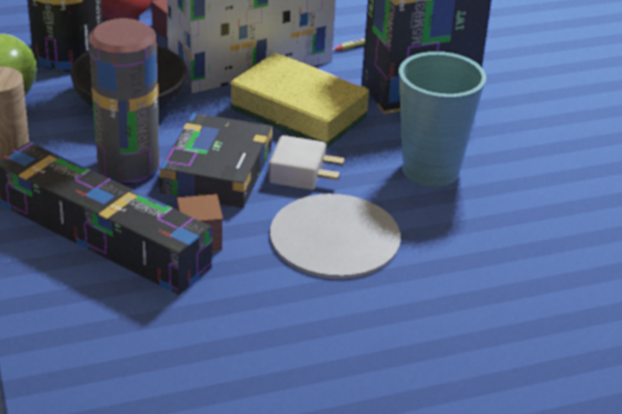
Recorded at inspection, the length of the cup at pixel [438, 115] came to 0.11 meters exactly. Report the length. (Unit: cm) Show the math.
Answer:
Real span = 11.0 cm, as given
So the length is 11.0 cm.
